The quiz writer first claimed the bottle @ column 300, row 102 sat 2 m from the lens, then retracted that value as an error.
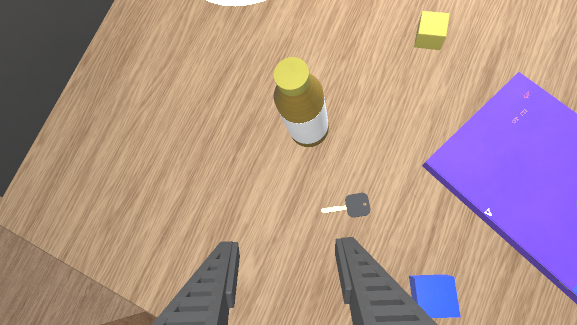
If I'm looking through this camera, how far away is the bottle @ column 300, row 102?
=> It's about 0.331 m away.
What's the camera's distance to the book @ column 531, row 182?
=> Depth: 0.38 m.
